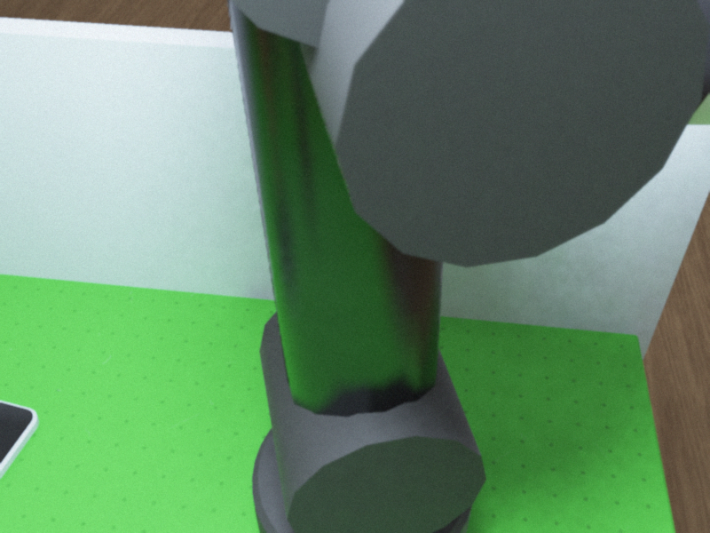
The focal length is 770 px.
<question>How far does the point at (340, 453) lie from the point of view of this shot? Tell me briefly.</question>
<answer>The depth is 349 mm.</answer>
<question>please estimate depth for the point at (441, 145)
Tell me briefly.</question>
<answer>It's 202 mm away.</answer>
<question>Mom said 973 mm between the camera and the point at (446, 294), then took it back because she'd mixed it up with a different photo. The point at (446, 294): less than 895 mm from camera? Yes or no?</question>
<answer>Yes</answer>
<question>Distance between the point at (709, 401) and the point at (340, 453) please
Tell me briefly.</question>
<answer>My estimate is 1527 mm.</answer>
